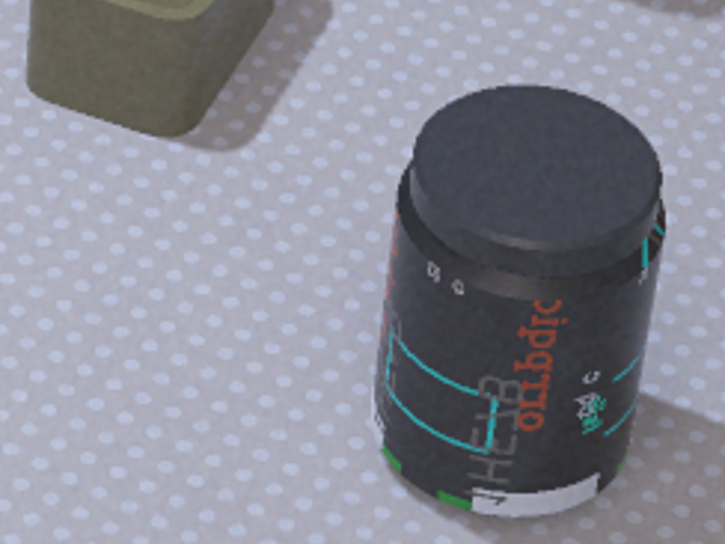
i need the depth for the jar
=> 1.57m
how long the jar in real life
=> 0.14m
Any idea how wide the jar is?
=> 0.08m
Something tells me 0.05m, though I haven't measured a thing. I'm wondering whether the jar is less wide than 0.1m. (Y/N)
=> Y
